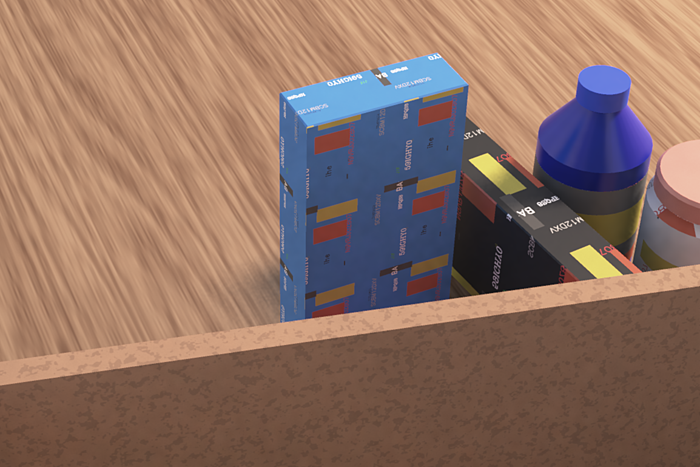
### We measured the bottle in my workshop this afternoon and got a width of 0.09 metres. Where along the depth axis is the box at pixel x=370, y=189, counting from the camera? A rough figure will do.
The distance between the lens and the box at pixel x=370, y=189 is 1.1 metres.

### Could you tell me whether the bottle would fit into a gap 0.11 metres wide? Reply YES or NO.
YES

